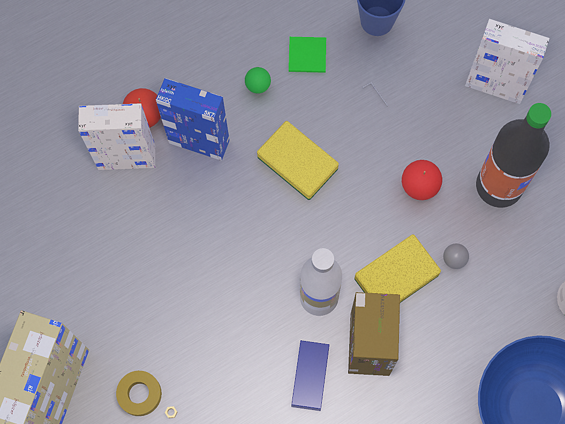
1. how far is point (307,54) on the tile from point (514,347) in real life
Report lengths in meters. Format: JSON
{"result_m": 0.6}
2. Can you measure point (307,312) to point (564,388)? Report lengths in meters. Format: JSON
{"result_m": 0.4}
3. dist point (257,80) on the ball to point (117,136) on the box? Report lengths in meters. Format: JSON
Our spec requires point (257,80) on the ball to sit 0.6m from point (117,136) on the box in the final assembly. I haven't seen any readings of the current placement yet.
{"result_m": 0.3}
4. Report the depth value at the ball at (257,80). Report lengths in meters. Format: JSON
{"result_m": 1.8}
